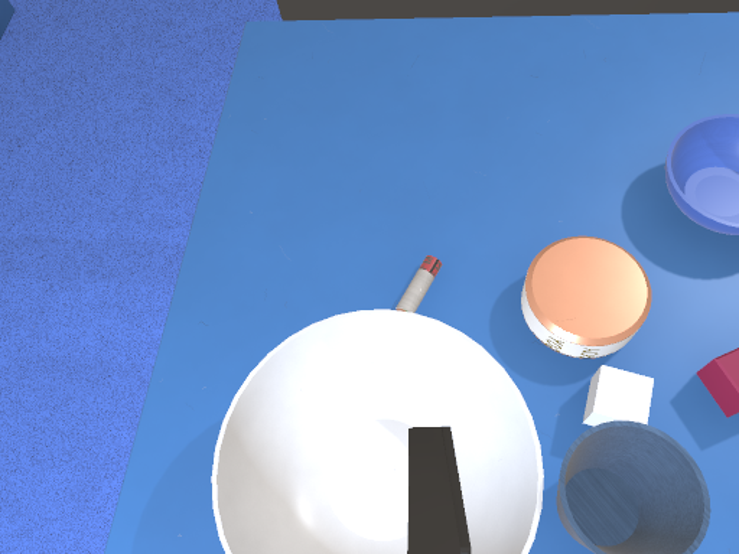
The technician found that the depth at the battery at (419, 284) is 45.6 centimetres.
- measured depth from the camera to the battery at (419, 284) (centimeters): 45.6
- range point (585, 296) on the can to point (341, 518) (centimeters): 22.3
